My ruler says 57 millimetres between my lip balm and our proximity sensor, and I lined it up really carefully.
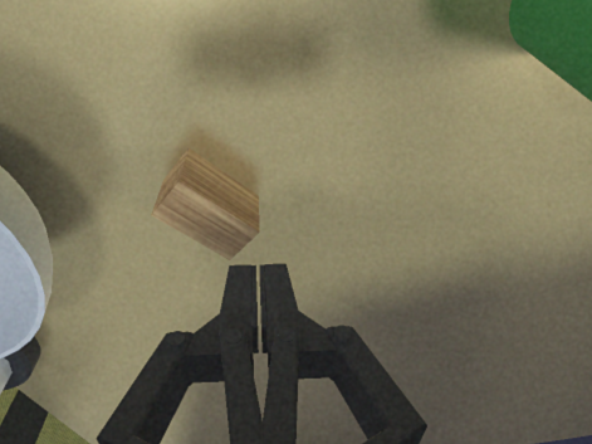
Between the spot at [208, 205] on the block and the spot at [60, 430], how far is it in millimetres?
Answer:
2473
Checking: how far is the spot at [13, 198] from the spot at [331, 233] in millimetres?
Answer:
186
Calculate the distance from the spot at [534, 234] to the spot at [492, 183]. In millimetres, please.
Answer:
63
